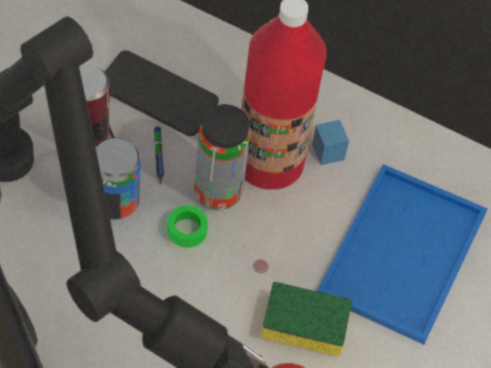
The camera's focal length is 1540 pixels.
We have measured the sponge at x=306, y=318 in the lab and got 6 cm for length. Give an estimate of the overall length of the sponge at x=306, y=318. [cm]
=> The span of the sponge at x=306, y=318 along its longest direction is 6 cm.
